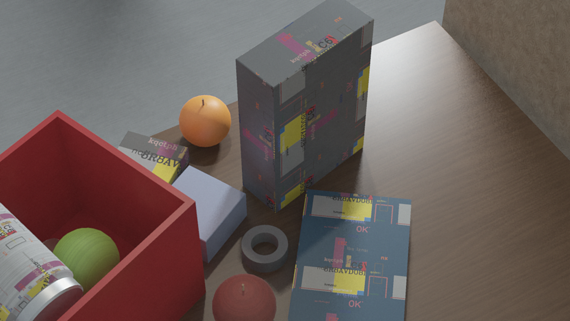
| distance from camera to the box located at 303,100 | 112.2 cm |
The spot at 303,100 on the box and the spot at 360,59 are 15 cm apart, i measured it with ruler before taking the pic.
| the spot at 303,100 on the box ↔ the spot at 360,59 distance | 15 cm |
